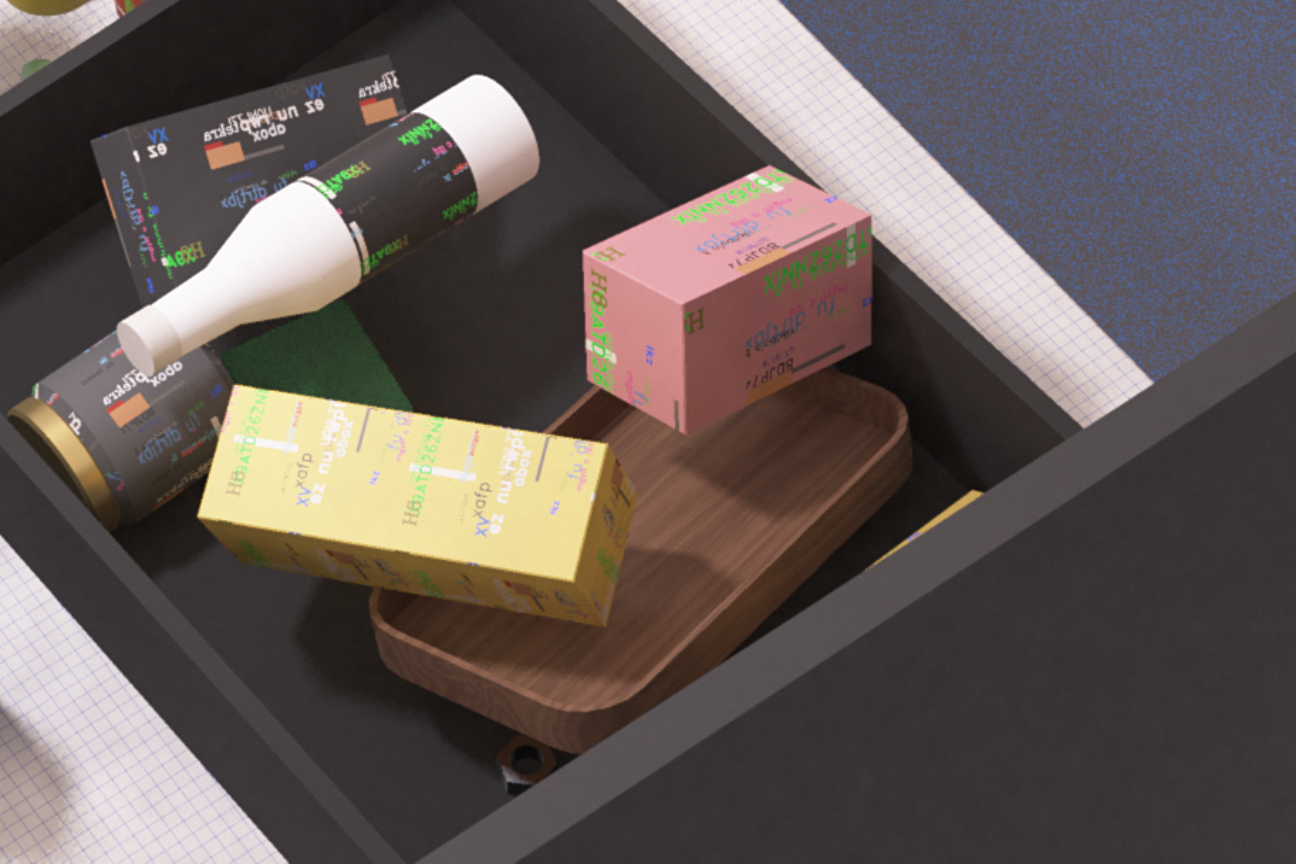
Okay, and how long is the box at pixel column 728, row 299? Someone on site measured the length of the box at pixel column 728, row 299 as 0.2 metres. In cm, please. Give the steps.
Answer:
Actual size ≈ 20.0 cm (as stated)
Answer: 20.0 cm
